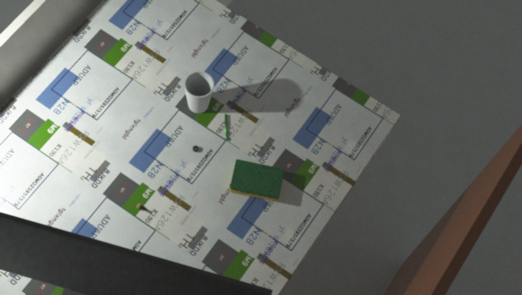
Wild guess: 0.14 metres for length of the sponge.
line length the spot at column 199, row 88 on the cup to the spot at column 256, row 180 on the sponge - 0.26 metres
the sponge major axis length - 0.11 metres
